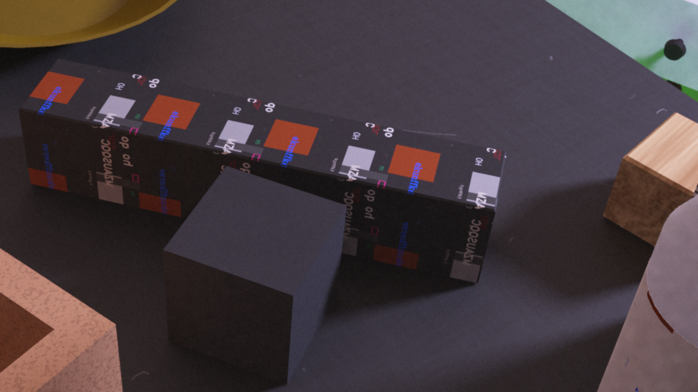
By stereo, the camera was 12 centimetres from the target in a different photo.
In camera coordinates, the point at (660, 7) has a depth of 133.7 centimetres.
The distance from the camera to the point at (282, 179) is 43.9 centimetres.
